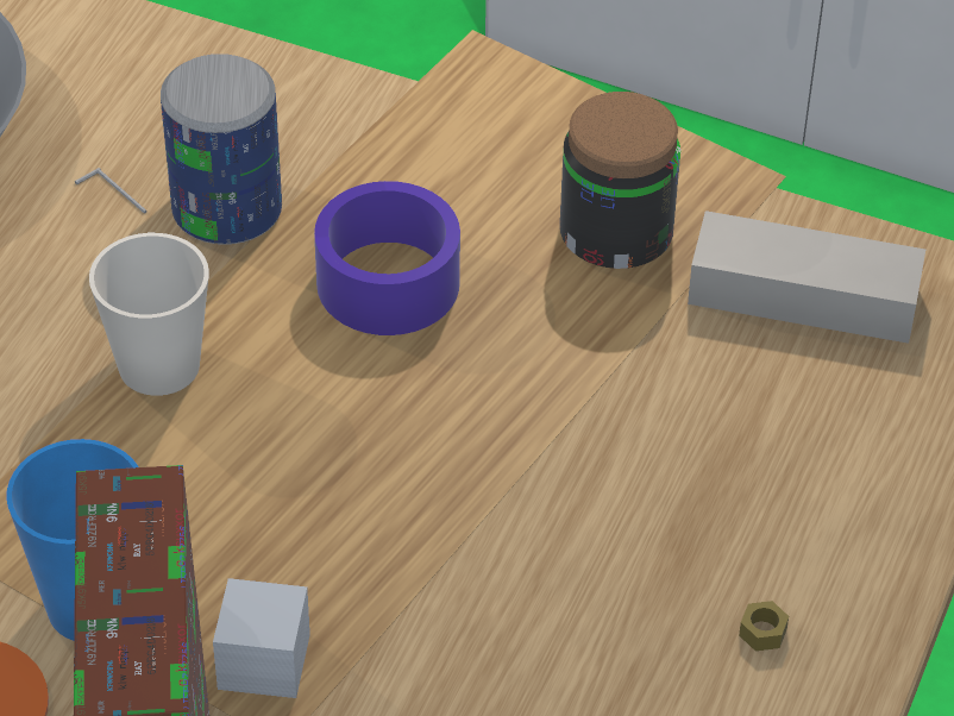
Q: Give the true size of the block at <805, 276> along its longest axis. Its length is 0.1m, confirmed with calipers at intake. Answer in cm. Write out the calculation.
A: True size ≈ 10.0 cm (your figure)
So the length is 10.0 cm.
